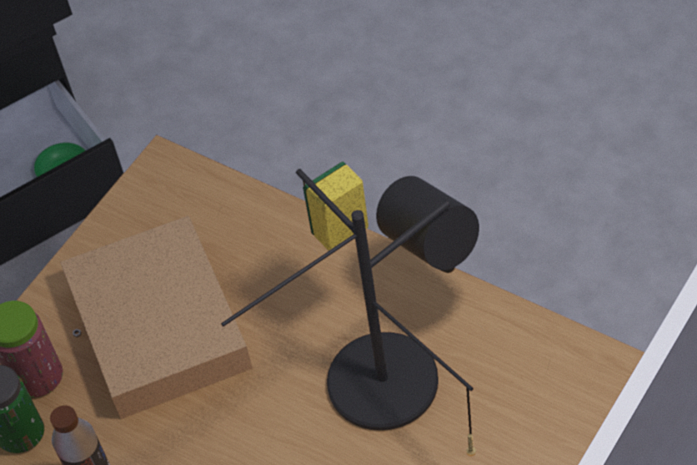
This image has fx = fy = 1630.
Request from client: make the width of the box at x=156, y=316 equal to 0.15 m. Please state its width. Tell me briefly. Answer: Something like 0.18 m.
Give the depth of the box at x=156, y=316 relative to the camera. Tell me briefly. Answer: Around 2.07 m.
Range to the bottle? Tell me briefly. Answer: 1.91 m from the camera.
